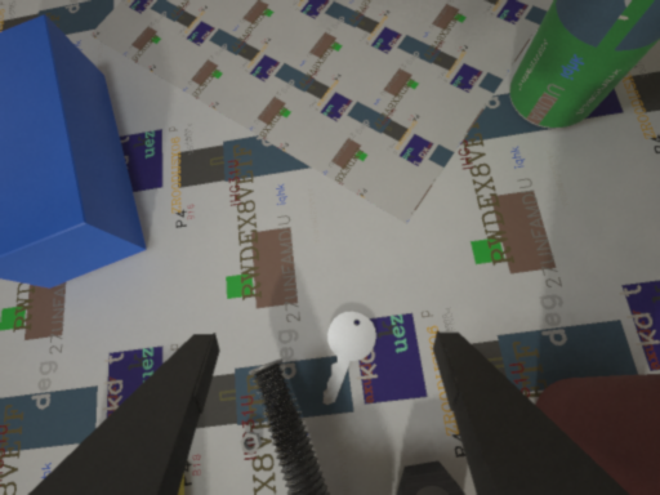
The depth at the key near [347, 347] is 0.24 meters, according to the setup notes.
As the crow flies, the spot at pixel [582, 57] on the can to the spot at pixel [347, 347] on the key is 0.21 meters.
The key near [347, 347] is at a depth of 0.24 meters.
